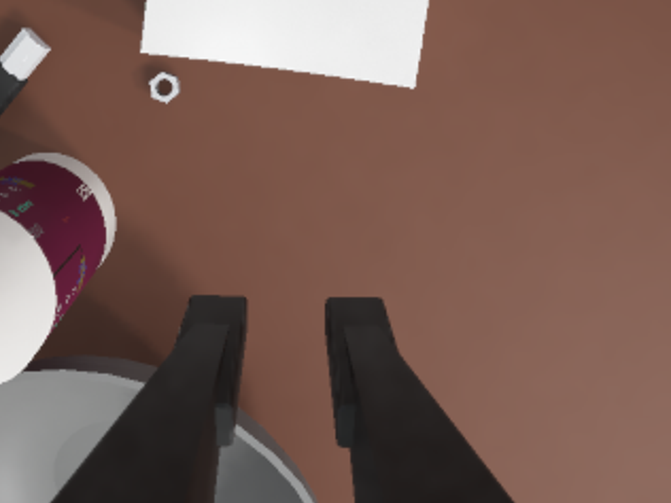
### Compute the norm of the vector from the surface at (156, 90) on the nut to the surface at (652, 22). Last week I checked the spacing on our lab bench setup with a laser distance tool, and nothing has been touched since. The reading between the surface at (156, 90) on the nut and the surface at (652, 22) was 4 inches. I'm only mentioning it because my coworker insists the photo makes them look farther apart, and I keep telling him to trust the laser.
4 inches.

